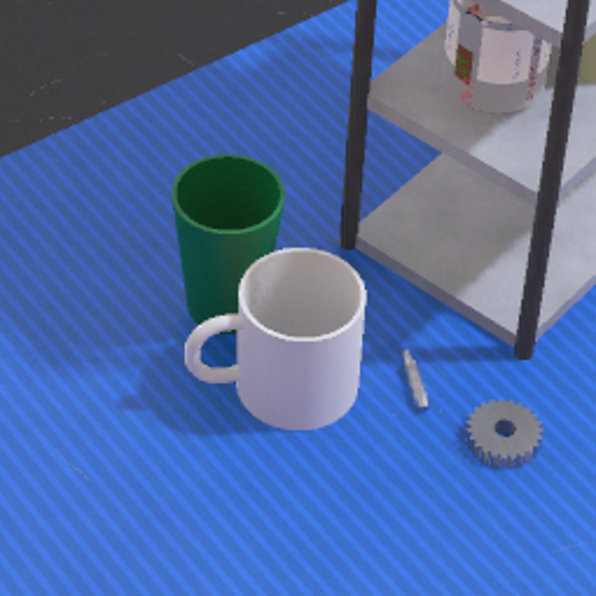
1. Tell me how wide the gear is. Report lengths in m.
0.05 meters.
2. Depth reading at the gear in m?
1.5 meters.
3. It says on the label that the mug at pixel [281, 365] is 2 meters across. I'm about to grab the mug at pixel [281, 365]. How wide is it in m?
About 0.09 meters, going by the photo. Is 2 meters a typo?
